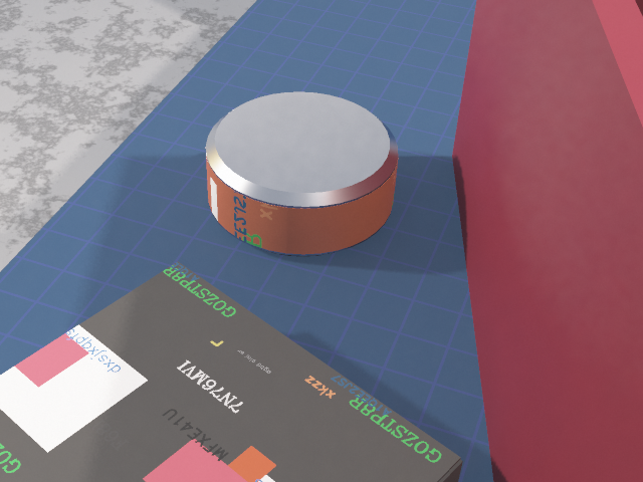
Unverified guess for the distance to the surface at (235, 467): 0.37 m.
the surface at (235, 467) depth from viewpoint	0.3 m.
